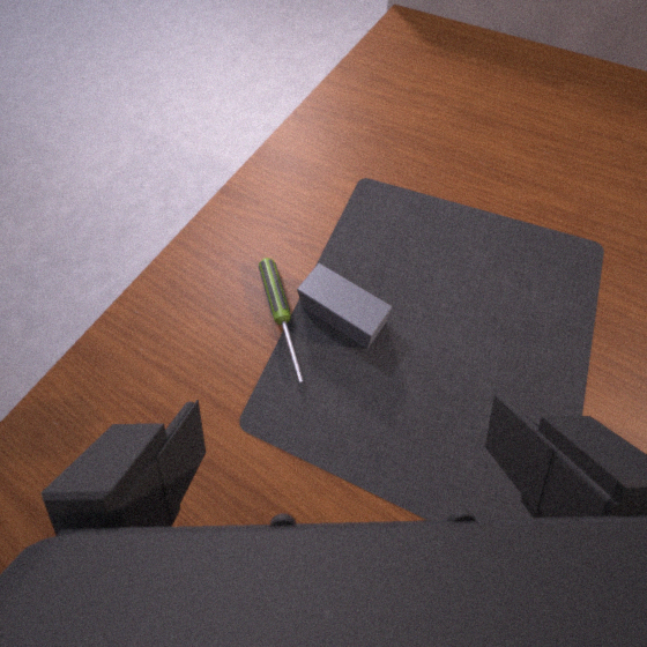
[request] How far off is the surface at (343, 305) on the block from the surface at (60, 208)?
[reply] Approx. 176.5 cm.
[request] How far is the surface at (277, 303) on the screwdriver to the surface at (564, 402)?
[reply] Approx. 26.8 cm.
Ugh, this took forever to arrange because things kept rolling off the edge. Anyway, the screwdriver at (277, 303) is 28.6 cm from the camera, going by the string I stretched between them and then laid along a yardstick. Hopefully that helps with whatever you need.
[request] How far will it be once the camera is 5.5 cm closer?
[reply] 23.1 cm.
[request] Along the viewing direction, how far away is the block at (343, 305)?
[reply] Approx. 25.9 cm.
